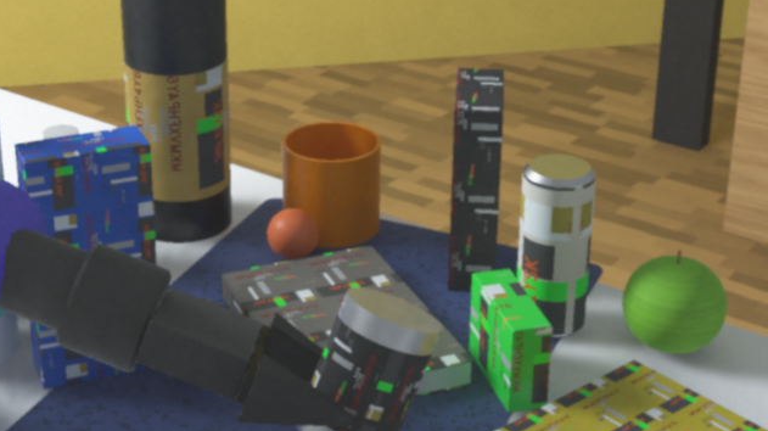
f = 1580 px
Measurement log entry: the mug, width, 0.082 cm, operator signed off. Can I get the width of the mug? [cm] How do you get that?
0.082 cm can't be right, so I'll go by the picture.
Depth ≈ 134.6 cm
Opposite edges: (282, 184), (379, 184)
Size in the image = 379 − 282 = 97 px
Physical size = depth × size in the image ÷ focal length = 134.6 × 97 ÷ 1580 = 8.3 cm
